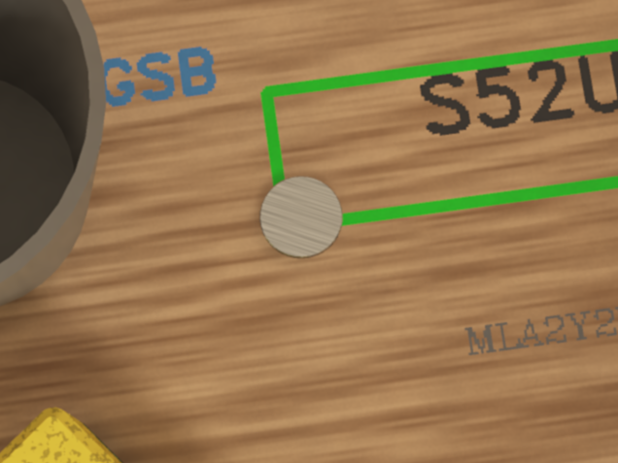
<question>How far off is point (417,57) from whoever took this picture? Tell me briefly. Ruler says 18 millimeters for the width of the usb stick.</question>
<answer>The distance from the camera to point (417,57) is 452 millimeters.</answer>
